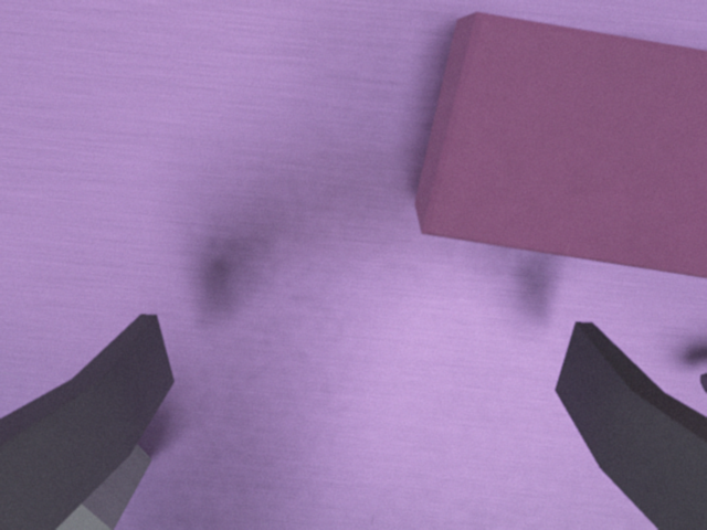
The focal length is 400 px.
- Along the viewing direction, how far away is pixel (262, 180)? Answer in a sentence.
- It's roughly 9.4 centimeters from the lens.
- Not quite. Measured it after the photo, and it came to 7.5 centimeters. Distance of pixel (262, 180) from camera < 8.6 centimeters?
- Yes
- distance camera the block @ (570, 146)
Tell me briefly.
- Depth: 5.4 centimeters.
